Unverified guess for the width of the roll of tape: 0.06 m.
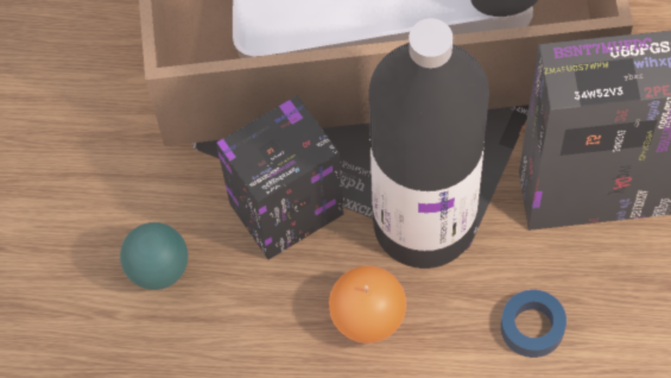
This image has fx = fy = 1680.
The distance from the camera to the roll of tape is 1.4 m.
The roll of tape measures 0.05 m across.
